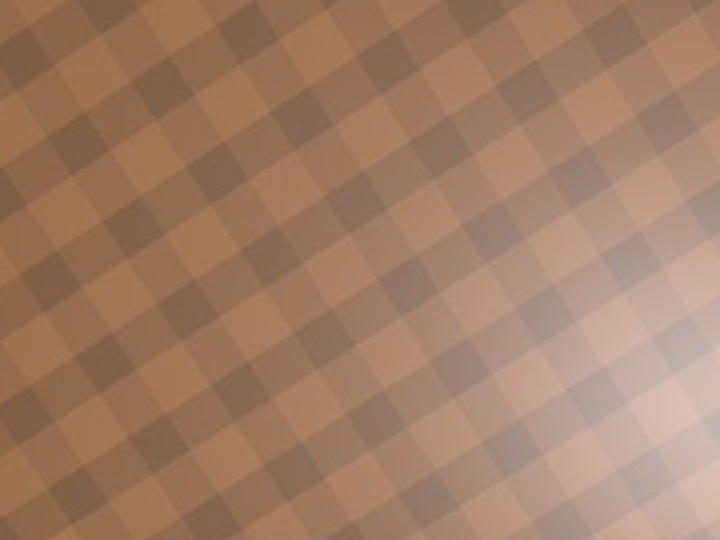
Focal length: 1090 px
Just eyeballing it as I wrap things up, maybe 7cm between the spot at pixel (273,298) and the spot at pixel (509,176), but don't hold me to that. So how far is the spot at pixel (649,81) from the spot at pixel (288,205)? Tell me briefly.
Approximately 8.2cm.
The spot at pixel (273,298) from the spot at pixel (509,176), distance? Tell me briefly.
My estimate is 5.8cm.
